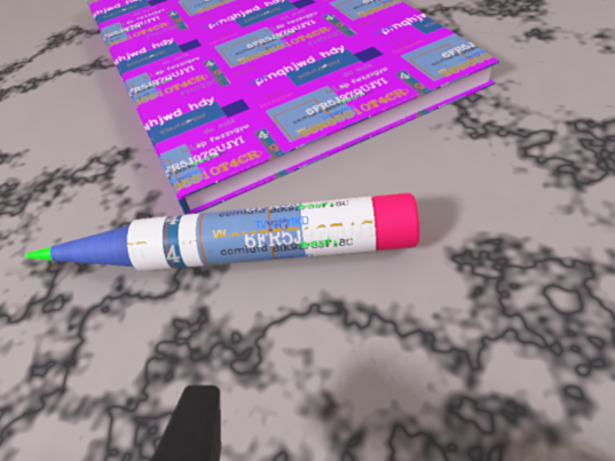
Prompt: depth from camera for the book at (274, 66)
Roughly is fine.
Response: 21 cm

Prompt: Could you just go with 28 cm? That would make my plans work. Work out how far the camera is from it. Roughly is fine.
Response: 21 cm

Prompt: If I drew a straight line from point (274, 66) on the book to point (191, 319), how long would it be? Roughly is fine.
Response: 12 cm

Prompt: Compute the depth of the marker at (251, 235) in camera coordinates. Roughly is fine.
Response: 15 cm

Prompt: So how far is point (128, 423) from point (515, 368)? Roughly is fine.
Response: 10 cm

